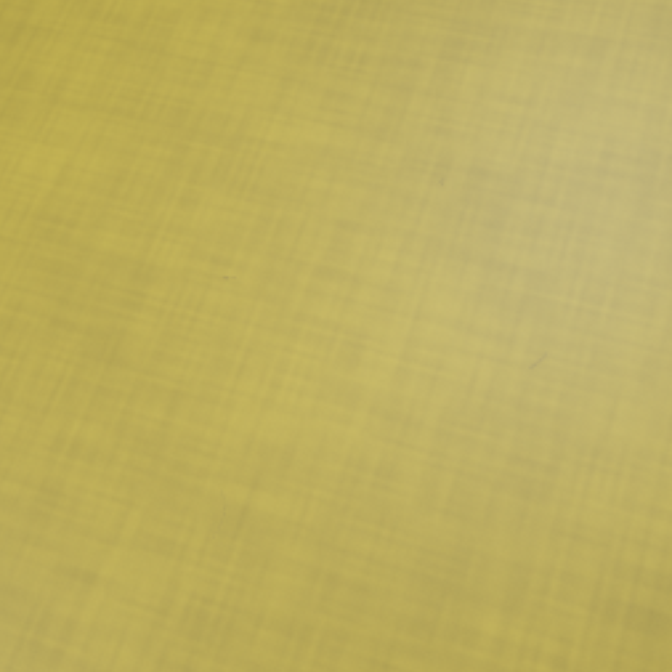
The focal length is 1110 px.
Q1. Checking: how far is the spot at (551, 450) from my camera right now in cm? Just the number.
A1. 20.5

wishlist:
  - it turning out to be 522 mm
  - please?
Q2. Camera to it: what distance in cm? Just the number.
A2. 20.5

